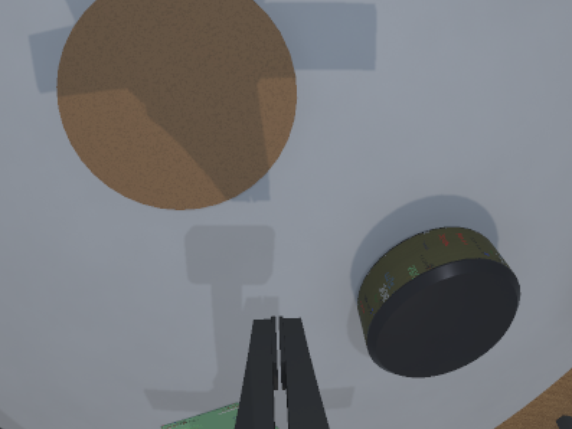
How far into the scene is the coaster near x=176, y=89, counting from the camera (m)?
Approximately 0.142 m.
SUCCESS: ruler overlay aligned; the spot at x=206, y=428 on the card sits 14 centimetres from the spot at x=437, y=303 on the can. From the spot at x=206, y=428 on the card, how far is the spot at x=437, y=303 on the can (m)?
0.14 m.
